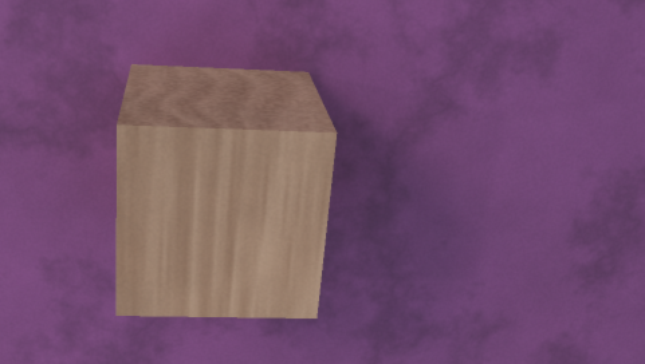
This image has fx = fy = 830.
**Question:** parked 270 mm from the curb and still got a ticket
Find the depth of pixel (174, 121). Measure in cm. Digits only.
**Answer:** 18

